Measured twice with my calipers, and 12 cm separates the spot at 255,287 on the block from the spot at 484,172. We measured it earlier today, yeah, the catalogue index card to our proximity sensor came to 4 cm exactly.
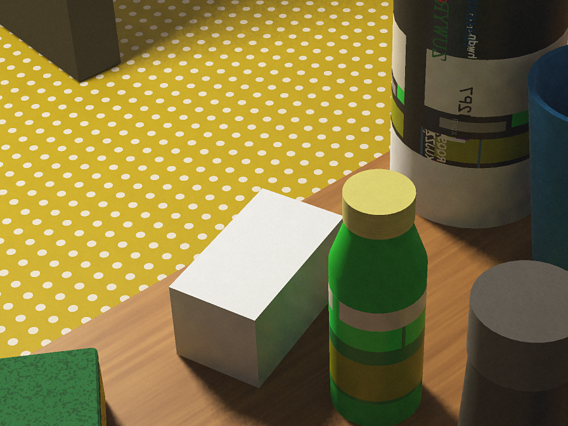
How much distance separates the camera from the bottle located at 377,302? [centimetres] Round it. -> 46
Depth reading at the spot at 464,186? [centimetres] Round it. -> 57
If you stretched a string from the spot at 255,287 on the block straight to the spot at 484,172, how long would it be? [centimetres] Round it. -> 12
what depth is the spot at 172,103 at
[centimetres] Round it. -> 161
